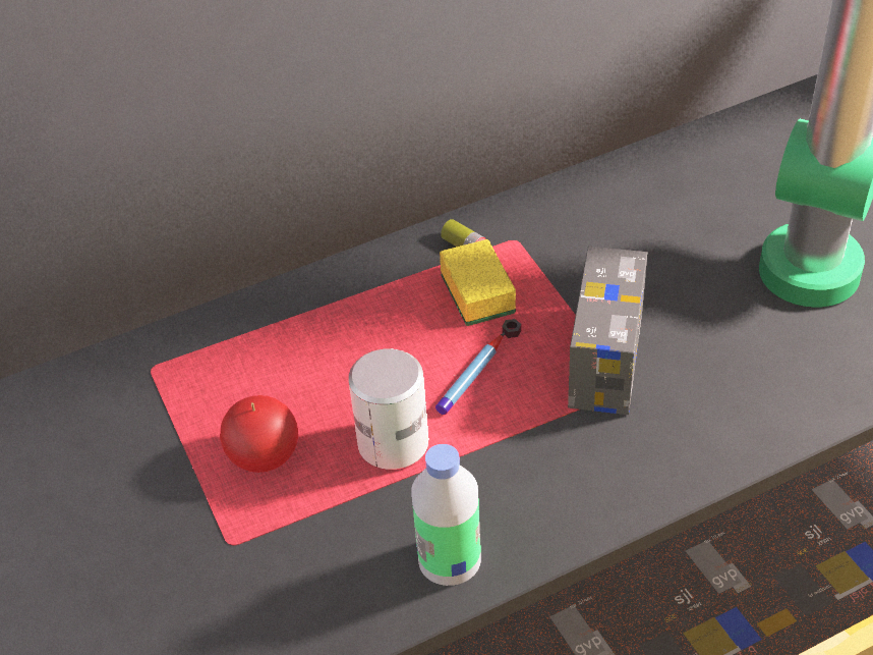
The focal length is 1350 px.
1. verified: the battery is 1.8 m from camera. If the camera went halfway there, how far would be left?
0.9 m.
